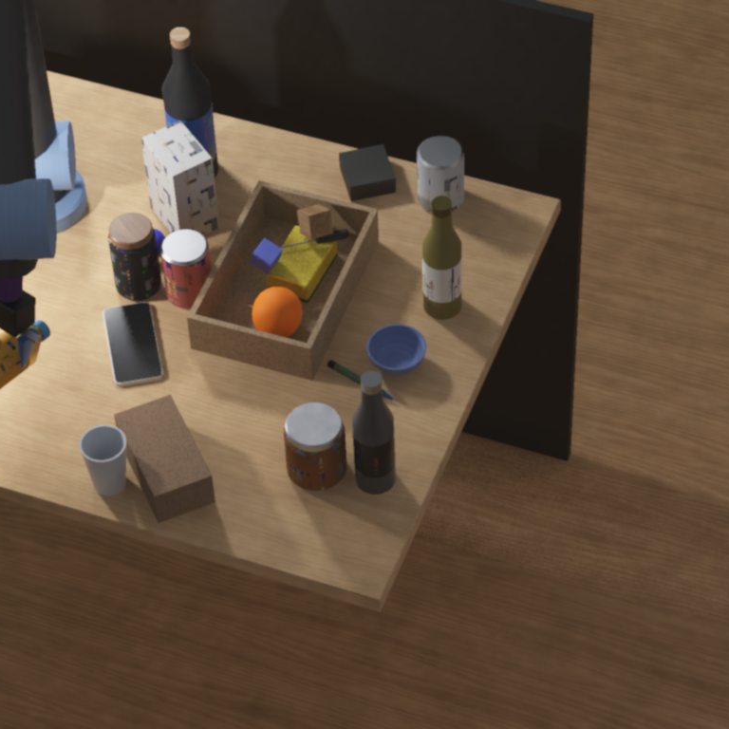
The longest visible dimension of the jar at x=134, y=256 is 0.14 meters.
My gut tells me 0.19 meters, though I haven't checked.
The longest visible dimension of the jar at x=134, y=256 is 0.14 meters.
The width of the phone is 0.08 meters.
